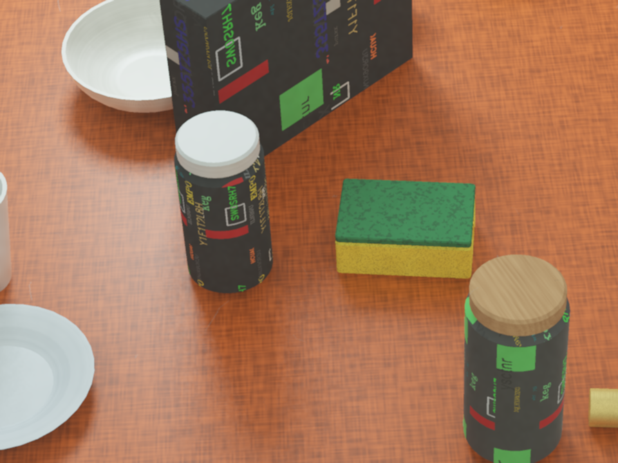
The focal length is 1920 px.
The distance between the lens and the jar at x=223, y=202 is 1.38 meters.
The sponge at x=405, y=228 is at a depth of 1.43 meters.
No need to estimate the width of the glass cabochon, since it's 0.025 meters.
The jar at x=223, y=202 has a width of 0.06 meters.
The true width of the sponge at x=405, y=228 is 0.1 meters.
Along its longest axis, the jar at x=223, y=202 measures 0.14 meters.
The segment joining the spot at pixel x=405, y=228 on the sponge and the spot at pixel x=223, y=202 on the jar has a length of 0.15 meters.
